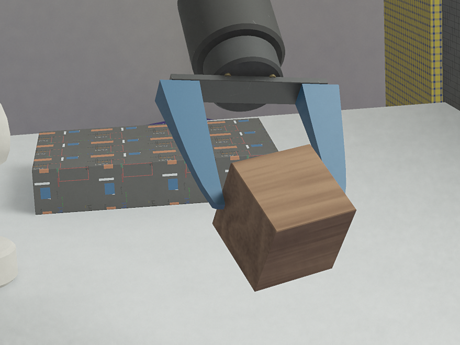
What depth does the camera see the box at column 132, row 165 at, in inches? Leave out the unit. 60.5
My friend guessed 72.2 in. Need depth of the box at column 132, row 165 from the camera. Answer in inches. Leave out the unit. 60.5
